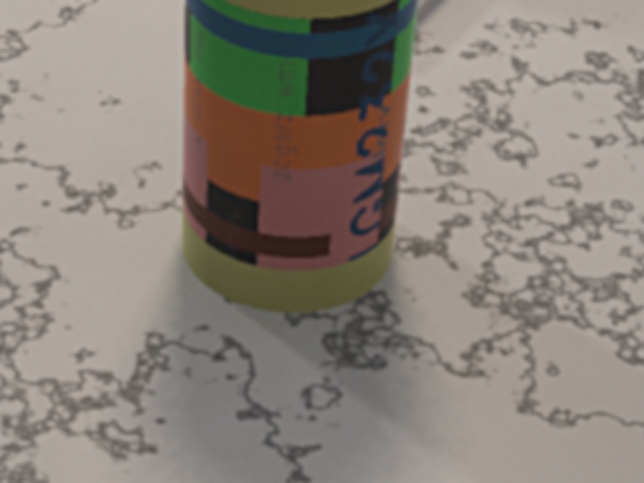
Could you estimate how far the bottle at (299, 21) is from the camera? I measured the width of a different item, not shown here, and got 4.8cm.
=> 45.8cm
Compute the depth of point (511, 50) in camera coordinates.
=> 62.2cm
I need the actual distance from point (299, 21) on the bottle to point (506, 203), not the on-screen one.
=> 12.5cm
